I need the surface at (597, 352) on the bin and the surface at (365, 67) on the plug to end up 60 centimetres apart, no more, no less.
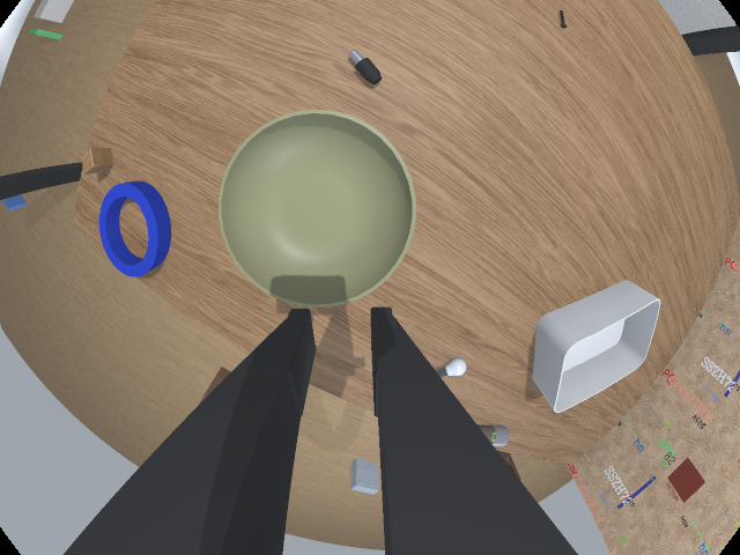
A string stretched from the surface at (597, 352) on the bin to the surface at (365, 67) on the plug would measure 47 centimetres.
